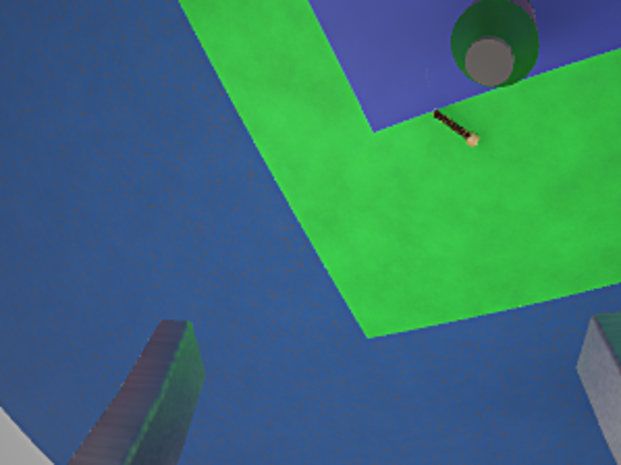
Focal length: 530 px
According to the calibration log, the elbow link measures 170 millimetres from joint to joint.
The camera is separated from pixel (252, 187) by 1650 millimetres.
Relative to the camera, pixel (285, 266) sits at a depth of 1768 millimetres.
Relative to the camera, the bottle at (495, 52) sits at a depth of 295 millimetres.
